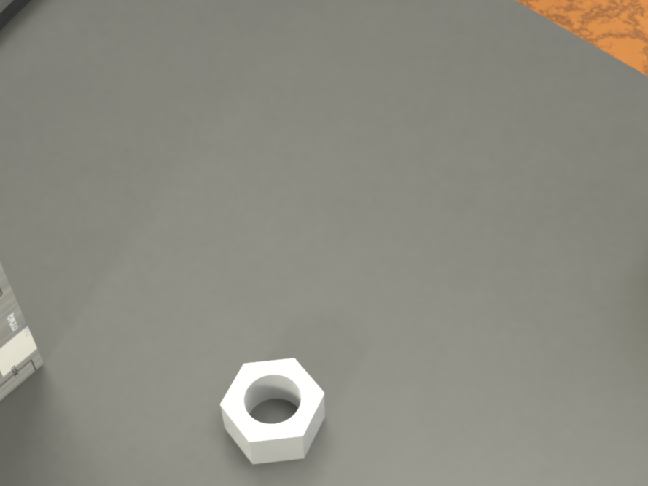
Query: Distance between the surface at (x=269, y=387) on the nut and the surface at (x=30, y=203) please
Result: 17.8 cm
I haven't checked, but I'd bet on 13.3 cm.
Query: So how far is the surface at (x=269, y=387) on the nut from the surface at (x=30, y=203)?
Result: 17.8 cm
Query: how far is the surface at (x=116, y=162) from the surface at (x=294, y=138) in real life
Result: 9.9 cm
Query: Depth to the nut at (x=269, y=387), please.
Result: 43.7 cm
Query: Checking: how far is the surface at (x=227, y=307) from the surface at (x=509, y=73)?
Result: 23.4 cm
